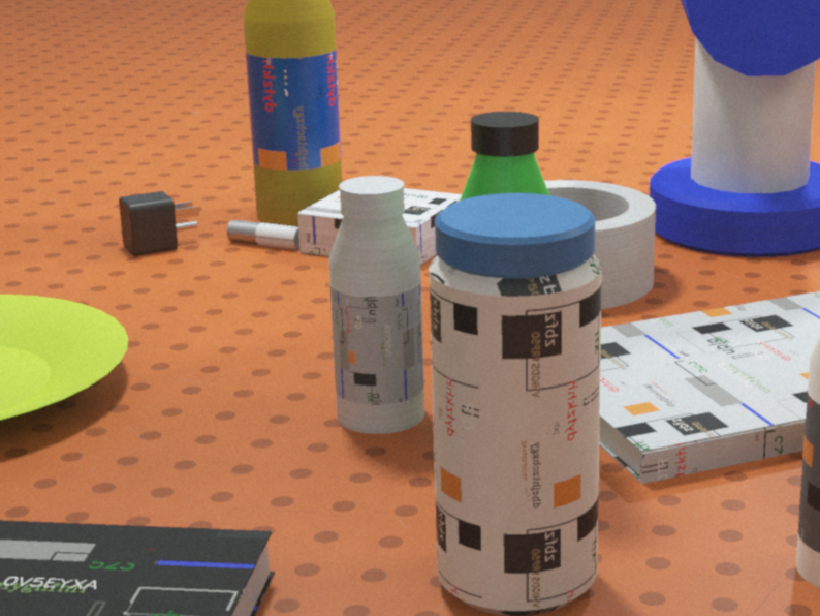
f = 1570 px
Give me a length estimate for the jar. 15.8 centimetres
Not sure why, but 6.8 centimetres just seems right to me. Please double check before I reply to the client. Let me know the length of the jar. 15.8 centimetres
